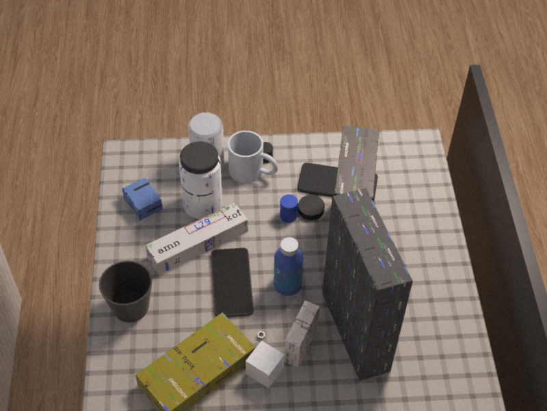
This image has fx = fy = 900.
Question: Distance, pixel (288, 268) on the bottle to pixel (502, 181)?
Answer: Approximately 0.4 m.

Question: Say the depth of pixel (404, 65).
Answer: Approximately 2.86 m.

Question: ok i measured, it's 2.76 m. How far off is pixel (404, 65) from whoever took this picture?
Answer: 2.76 m.

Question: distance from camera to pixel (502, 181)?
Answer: Approximately 1.51 m.

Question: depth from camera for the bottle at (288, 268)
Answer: Approximately 1.49 m.

